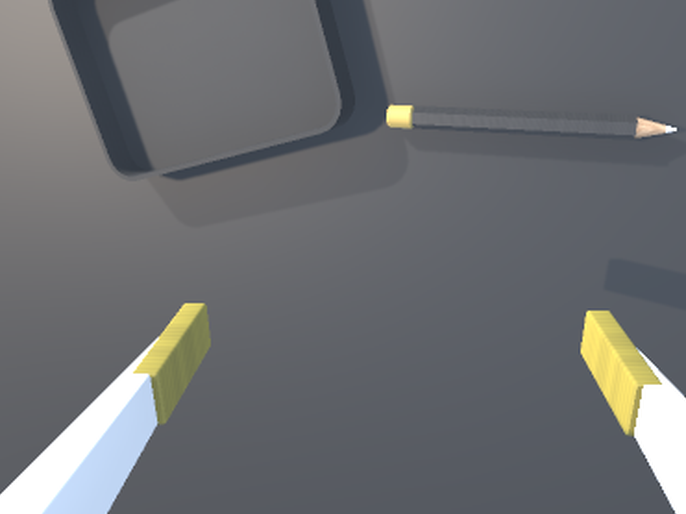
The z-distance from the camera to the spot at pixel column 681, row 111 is 21.6 cm.
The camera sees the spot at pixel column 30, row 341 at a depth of 38.3 cm.
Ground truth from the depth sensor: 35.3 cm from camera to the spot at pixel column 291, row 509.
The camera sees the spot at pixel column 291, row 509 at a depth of 35.3 cm.
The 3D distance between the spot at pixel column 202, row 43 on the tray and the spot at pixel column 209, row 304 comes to 13.3 cm.
